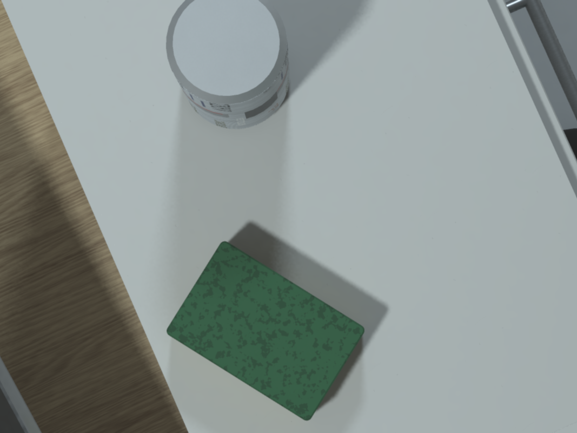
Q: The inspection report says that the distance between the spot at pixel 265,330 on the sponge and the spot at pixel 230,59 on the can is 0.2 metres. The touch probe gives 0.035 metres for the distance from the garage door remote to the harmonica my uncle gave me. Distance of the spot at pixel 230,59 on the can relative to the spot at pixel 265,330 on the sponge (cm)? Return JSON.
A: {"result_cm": 20}
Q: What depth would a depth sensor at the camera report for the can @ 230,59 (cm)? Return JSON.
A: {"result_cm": 104.5}
